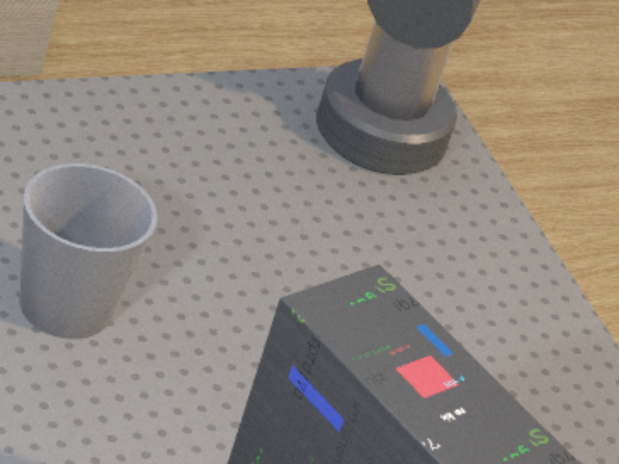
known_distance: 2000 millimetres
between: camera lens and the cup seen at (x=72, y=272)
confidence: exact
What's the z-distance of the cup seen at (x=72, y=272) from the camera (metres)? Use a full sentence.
Along the camera's viewing axis, the cup seen at (x=72, y=272) is 2 m out.
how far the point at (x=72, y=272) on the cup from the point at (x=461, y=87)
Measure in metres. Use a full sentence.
From the point at (x=72, y=272) on the cup to the point at (x=461, y=87) it is 2.32 m.
